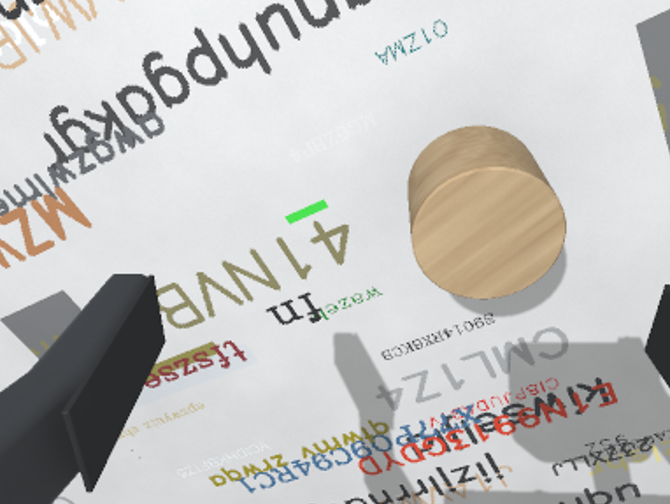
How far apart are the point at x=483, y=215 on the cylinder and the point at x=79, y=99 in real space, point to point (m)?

Roughly 0.135 m.

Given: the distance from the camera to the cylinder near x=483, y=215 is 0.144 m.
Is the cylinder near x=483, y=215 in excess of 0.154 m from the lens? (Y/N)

N.

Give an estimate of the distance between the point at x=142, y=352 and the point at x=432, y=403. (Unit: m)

I get 0.153 m.

